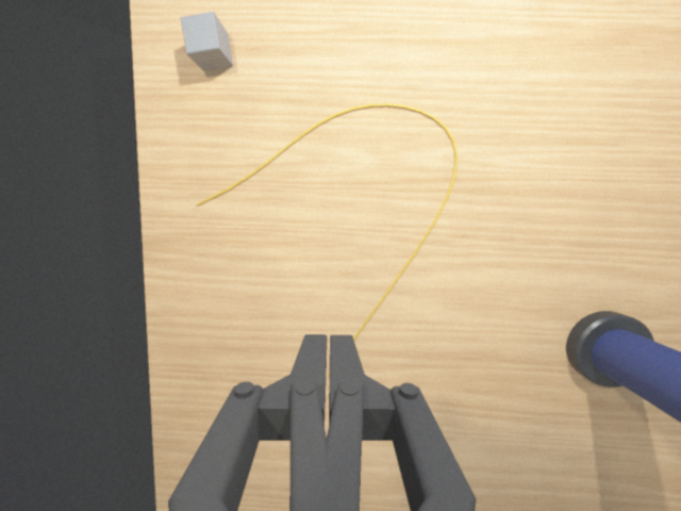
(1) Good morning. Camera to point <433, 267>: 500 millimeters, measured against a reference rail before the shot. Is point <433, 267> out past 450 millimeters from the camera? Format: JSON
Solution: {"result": true}
